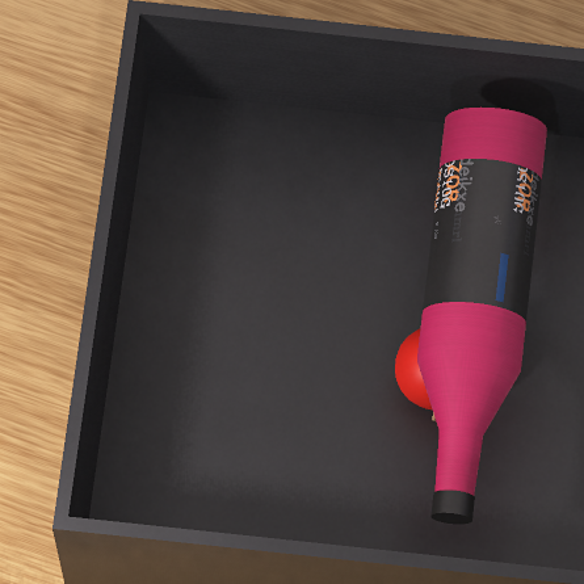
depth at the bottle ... 371 cm.
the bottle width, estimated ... 7 cm.
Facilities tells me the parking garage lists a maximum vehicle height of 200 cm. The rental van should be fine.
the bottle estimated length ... 31 cm.
